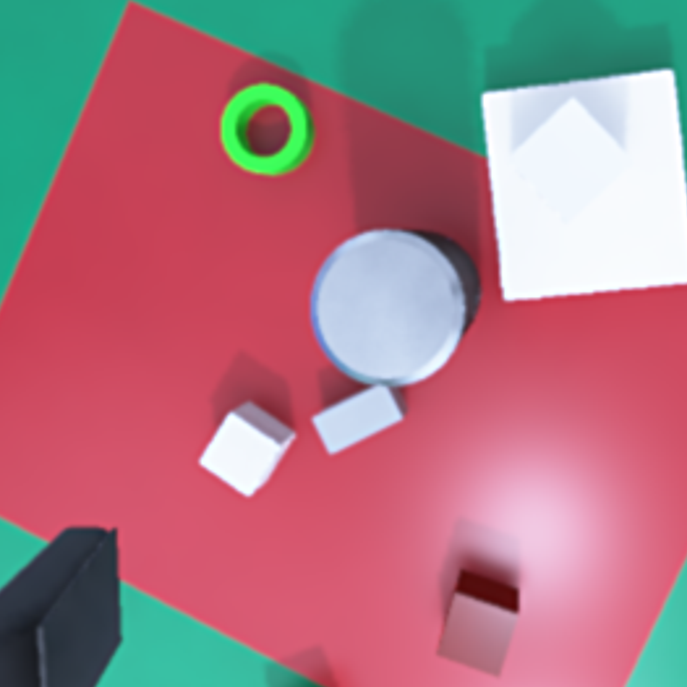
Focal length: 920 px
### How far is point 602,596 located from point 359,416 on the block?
0.163 m

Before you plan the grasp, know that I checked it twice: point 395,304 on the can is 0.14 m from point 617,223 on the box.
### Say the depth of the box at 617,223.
0.445 m

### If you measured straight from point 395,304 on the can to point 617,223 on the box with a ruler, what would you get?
0.14 m

